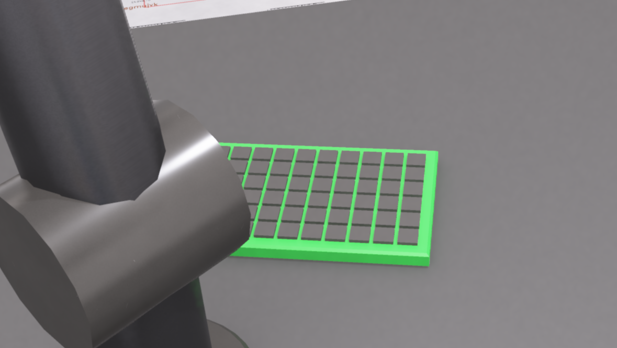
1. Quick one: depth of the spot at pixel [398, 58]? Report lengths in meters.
Depth: 1.069 metres.
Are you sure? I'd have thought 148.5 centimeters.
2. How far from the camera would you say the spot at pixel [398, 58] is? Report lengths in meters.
The spot at pixel [398, 58] sits about 1.069 metres away.
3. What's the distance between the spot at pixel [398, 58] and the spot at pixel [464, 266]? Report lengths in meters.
Close to 0.294 metres.
